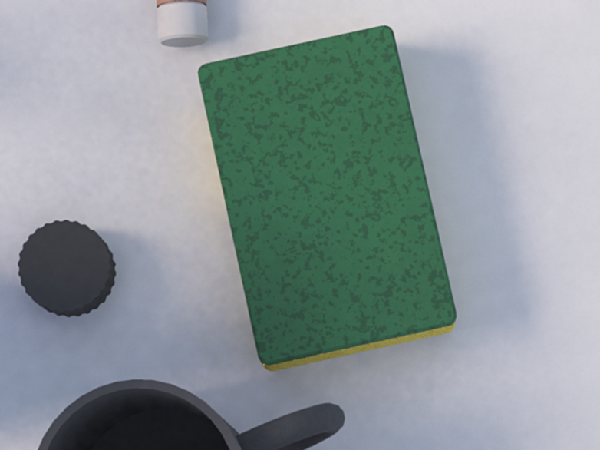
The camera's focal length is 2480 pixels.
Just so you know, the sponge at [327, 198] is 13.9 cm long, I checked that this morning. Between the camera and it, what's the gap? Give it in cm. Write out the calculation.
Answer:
Actual size = 13.9 cm (as stated)
Edges: (294, 44), (360, 351)
Size in the image = √((360 − 294)² + (351 − 44)²) = 314 px
Depth = focal length × actual size / size in the image = 2480 × 13.9 / 314 = 109.8 cm
